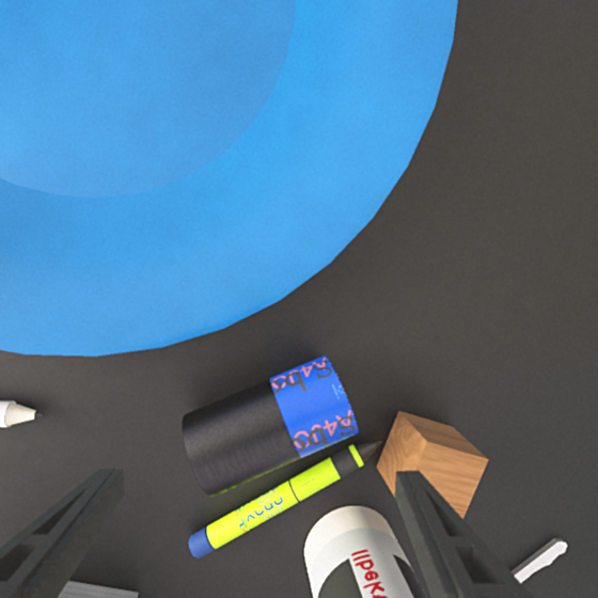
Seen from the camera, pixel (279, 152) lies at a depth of 15.8 centimeters.
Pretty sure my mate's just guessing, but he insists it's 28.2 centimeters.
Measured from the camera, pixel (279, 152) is 15.8 centimeters away.
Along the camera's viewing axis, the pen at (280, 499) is 18.1 centimeters out.
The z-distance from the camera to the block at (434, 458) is 16.7 centimeters.
